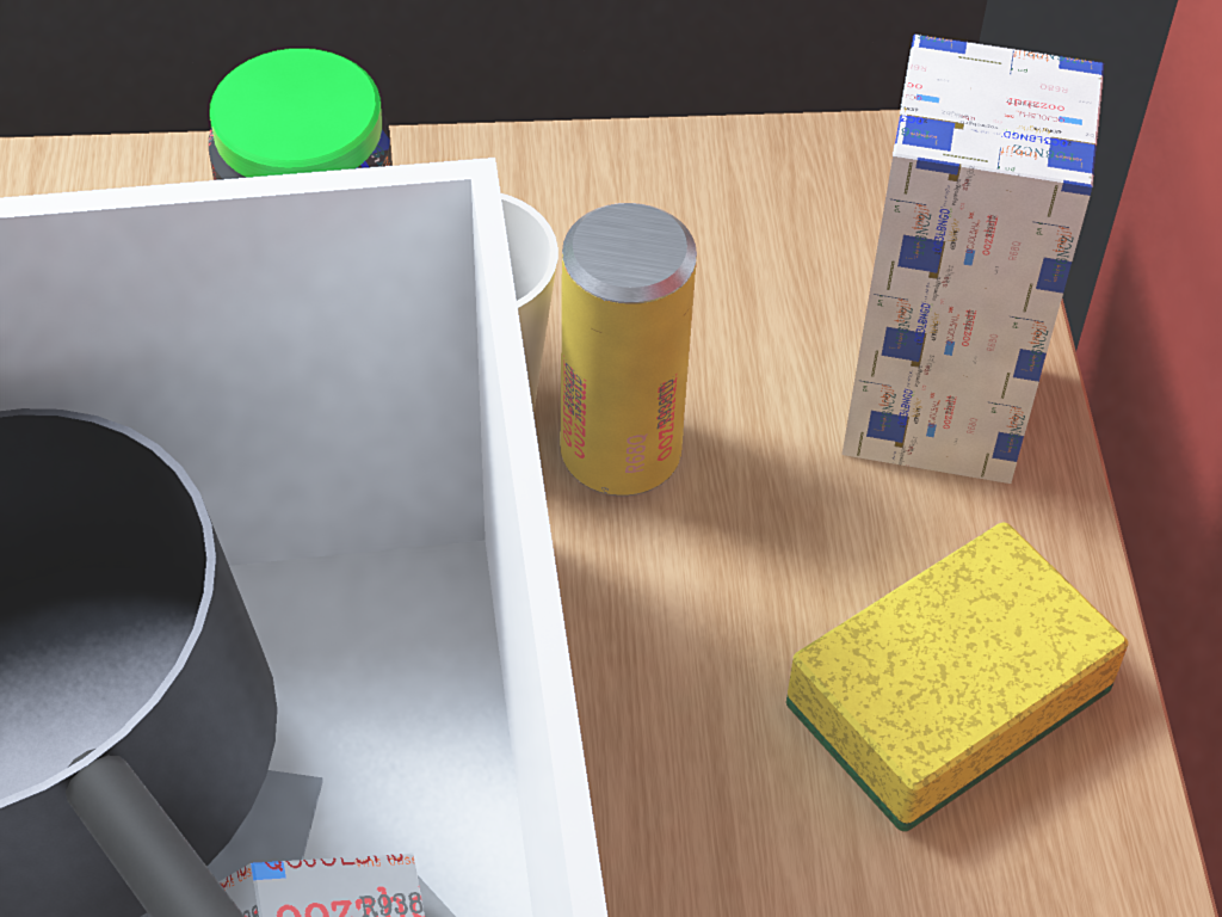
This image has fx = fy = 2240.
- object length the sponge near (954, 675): 12 cm
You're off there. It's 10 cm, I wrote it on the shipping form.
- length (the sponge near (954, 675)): 10 cm
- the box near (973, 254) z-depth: 72.9 cm
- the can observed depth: 74.1 cm
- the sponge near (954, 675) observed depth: 73.2 cm
